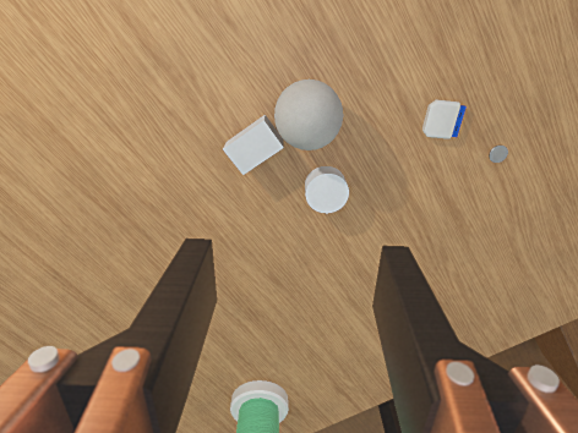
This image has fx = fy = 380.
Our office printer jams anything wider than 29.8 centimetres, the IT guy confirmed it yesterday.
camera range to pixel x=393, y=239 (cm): 46.9
